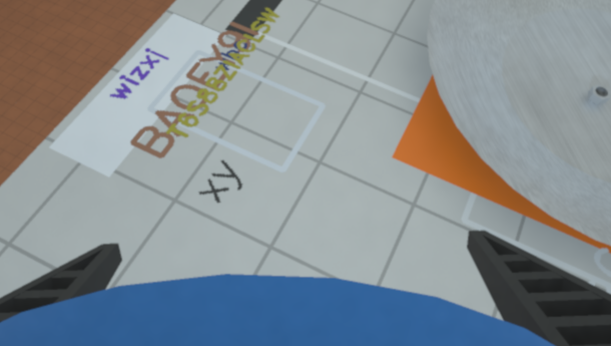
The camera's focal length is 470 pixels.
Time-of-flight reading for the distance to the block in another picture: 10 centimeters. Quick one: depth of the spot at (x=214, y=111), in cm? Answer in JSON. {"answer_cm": 24.9}
